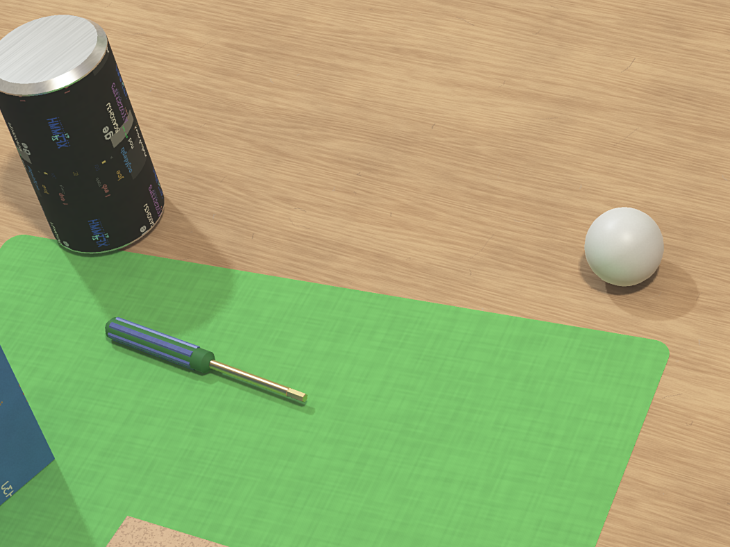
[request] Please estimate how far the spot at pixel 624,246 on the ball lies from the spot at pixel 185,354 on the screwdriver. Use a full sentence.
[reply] Measured point to point, the spot at pixel 624,246 on the ball and the spot at pixel 185,354 on the screwdriver are 229 mm apart.
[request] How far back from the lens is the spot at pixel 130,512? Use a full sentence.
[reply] The camera depth at the spot at pixel 130,512 is 870 mm.
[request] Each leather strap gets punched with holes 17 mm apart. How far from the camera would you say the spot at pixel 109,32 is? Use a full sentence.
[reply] Relative to the camera, the spot at pixel 109,32 sits at a depth of 1165 mm.
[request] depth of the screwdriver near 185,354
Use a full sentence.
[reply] Relative to the camera, the screwdriver near 185,354 sits at a depth of 924 mm.
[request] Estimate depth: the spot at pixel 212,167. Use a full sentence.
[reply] The spot at pixel 212,167 is at a depth of 1046 mm.
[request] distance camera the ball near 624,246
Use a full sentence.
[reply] The ball near 624,246 sits 887 mm from the camera.
